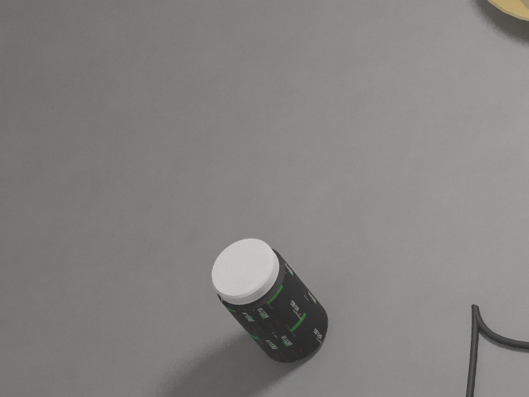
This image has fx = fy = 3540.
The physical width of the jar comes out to 7 cm.
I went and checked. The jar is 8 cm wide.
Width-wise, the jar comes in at 8 cm.
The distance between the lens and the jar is 379 cm.
